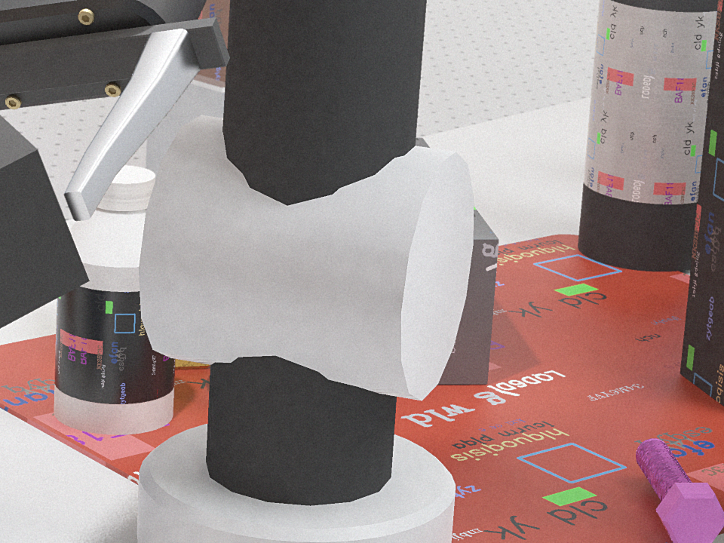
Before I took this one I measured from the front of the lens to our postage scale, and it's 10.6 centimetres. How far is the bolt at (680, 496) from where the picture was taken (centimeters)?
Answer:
It's roughly 114.1 centimetres from the lens.
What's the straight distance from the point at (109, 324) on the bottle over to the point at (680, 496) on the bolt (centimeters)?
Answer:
About 27 centimetres apart.
